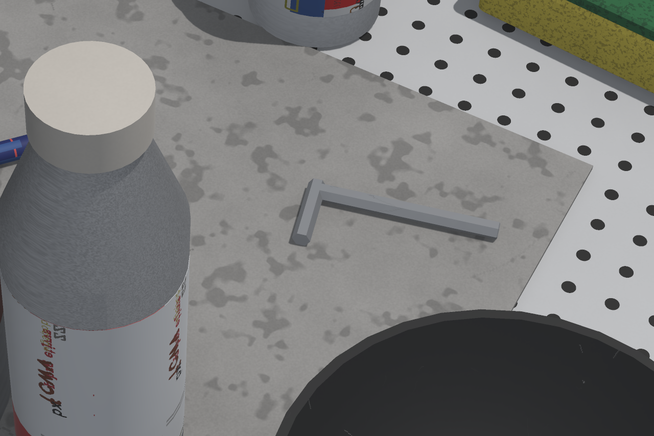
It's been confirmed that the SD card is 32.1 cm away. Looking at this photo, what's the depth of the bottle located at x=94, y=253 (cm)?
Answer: Roughly 42.1 cm
